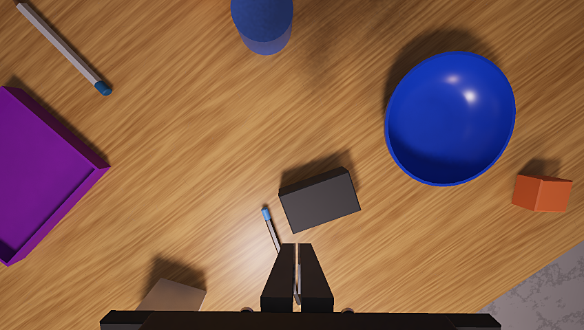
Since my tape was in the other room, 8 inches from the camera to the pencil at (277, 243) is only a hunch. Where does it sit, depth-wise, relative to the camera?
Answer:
around 10.7 inches
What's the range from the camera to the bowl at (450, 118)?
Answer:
around 10.2 inches
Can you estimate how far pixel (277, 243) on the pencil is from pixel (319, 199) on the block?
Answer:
around 3.1 inches
